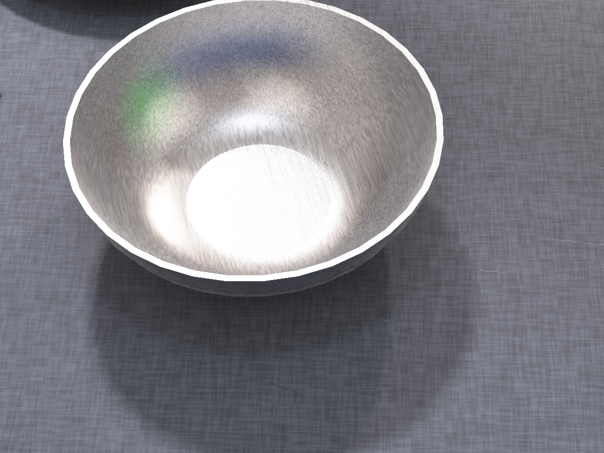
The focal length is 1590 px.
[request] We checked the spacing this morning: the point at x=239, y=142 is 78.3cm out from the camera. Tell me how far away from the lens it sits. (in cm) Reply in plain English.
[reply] 78.3cm.
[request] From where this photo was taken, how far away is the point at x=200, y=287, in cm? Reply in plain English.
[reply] Depth: 68.2cm.
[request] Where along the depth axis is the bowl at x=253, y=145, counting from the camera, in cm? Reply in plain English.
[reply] The depth is 78.2cm.
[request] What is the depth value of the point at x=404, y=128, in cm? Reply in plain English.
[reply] It's 75.2cm away.
